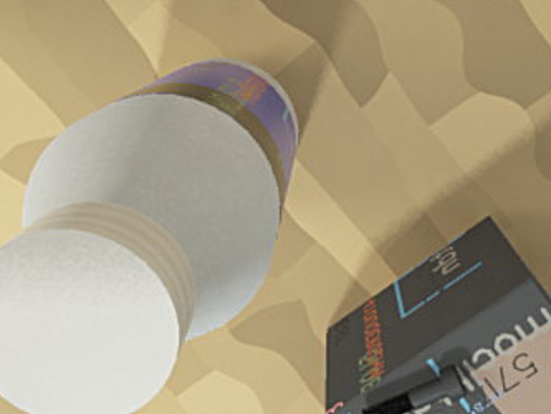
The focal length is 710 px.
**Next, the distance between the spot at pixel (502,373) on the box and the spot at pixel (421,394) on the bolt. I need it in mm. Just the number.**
25

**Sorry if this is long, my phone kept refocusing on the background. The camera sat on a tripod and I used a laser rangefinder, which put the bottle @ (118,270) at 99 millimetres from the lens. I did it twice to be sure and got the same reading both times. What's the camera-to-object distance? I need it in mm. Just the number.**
99

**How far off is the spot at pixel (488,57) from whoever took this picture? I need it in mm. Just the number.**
225

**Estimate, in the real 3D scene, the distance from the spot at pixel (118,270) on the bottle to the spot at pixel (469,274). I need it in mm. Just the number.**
141

